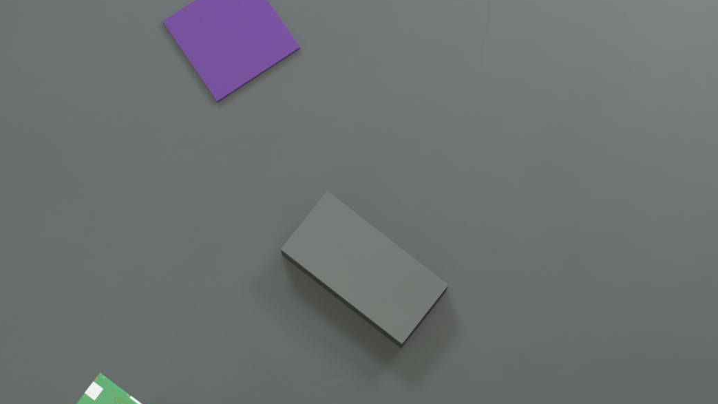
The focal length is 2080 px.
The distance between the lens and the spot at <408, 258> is 97 centimetres.
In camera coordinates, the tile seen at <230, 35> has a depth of 101 centimetres.
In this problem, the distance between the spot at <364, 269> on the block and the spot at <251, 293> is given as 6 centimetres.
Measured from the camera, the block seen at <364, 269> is 100 centimetres away.
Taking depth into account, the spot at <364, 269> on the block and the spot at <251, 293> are 6 centimetres apart.
